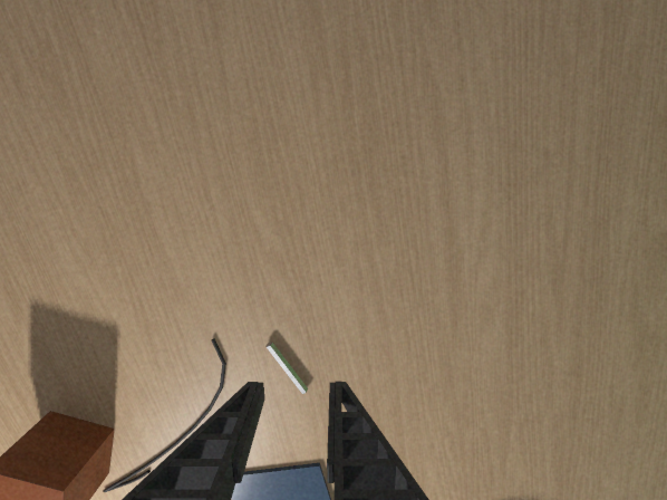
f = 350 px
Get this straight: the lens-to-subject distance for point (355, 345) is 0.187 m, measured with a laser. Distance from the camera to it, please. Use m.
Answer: 0.187
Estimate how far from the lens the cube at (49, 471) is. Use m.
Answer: 0.185
